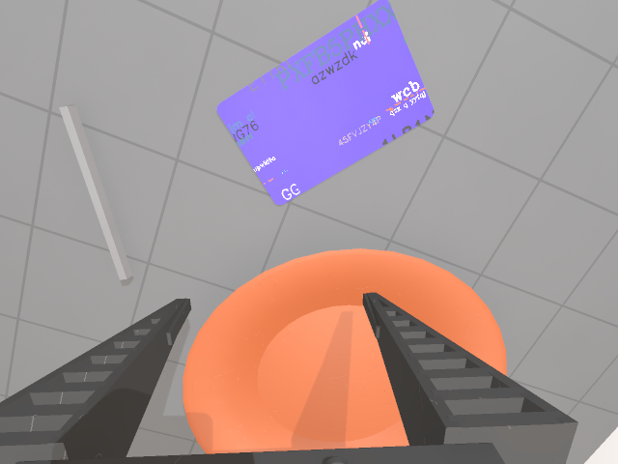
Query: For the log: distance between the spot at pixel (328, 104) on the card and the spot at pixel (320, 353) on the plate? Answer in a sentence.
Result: I get 134 mm.
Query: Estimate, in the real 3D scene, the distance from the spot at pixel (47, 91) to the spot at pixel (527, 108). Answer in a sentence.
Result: My estimate is 216 mm.
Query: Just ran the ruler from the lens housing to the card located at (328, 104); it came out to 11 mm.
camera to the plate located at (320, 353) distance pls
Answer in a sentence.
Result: The camera is 193 mm from the plate located at (320, 353).
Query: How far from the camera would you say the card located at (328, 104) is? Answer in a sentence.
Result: 11 mm can't be right. It looks like about 151 mm.
